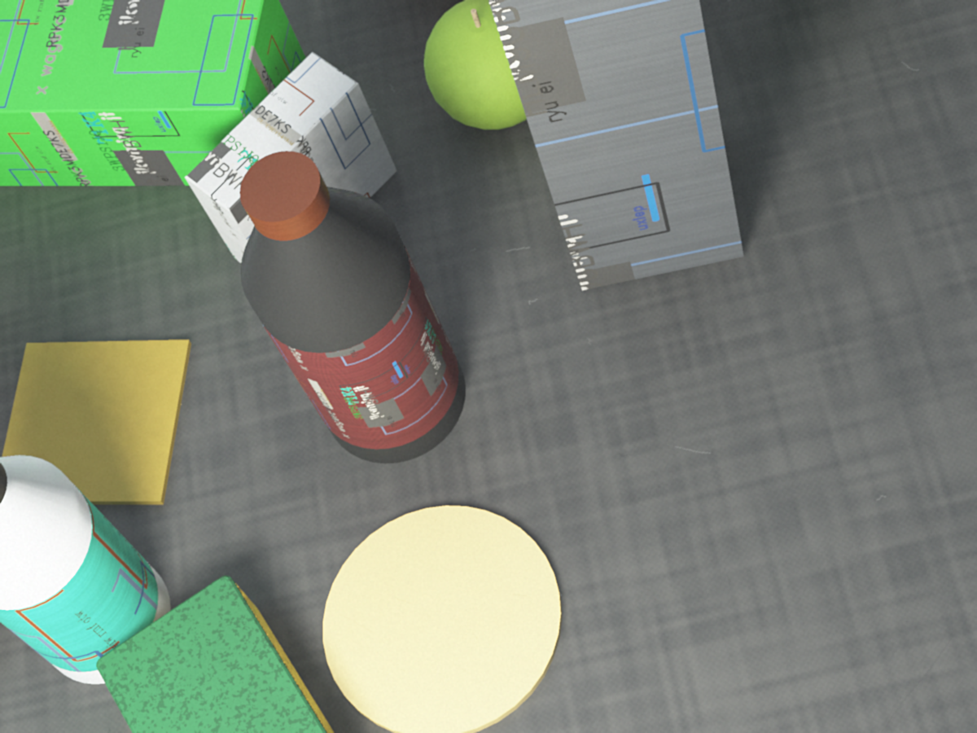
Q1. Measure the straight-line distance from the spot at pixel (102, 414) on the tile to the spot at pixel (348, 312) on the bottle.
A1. Straight line: 19 cm.

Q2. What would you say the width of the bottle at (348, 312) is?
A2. Roughly 6 cm.

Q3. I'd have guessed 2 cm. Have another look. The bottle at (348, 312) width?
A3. Something like 6 cm.

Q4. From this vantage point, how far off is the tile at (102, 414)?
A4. Somewhere near 87 cm.

